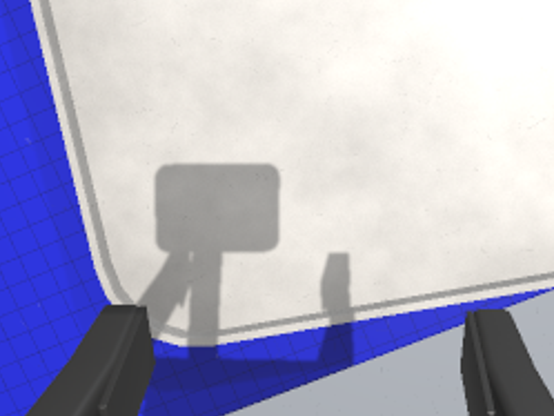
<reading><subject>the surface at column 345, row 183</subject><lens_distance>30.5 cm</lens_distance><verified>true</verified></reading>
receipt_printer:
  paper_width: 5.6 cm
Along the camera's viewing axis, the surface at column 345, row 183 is 30.5 cm out.
